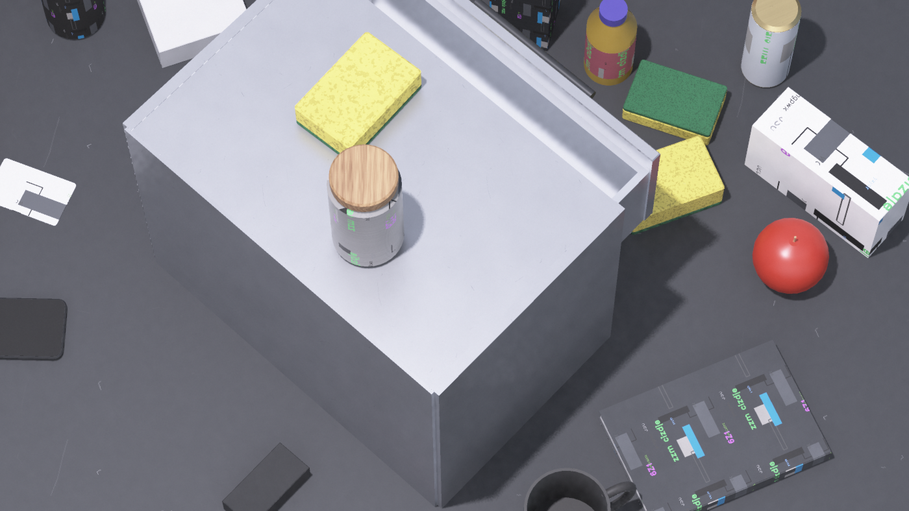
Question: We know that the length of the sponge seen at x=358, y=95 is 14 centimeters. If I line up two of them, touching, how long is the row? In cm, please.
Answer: 28

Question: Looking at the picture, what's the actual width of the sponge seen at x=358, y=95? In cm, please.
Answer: 9

